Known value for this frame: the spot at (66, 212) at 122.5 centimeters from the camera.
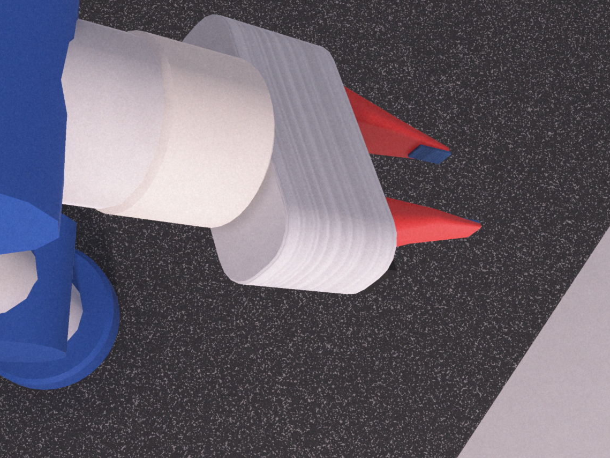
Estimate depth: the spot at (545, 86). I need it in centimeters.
126.5 centimeters
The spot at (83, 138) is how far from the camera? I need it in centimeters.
48.8 centimeters
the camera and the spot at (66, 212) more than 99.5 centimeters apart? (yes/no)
Yes
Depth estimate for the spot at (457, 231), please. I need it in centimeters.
70.4 centimeters
